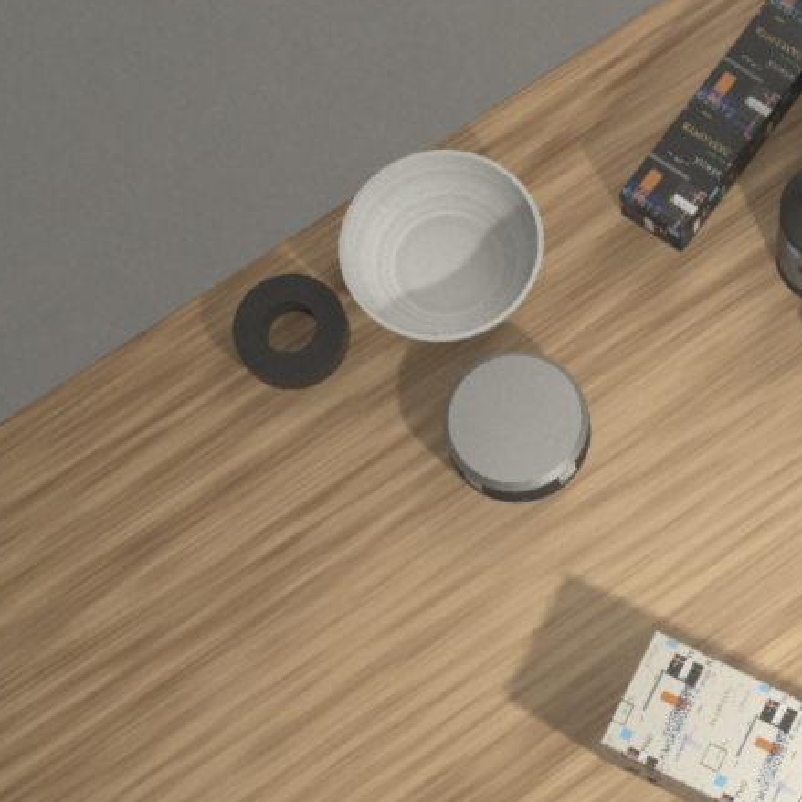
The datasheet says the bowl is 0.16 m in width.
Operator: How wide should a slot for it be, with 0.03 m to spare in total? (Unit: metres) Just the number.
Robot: 0.19
